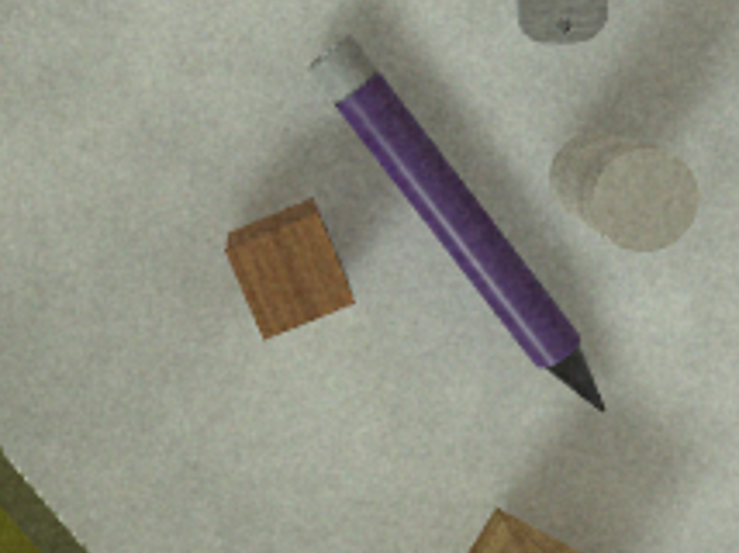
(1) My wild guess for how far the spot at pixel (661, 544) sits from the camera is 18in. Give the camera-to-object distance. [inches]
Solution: 13.7in.
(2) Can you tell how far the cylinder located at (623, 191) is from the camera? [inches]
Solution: 10.9in.
